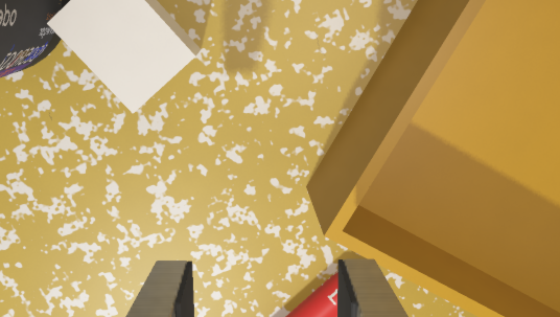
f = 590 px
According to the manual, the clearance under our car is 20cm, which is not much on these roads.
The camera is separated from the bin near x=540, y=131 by 24cm.
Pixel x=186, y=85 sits 23cm from the camera.
